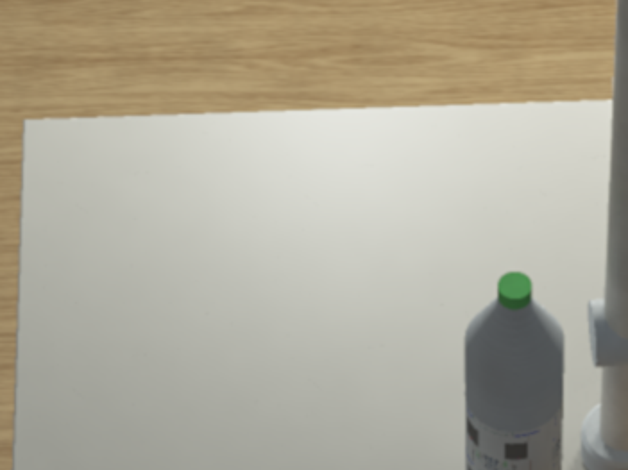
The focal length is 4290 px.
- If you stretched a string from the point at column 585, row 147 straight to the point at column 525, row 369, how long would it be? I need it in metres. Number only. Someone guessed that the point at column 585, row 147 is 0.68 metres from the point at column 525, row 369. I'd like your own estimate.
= 0.52
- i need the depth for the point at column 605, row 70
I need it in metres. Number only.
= 5.23
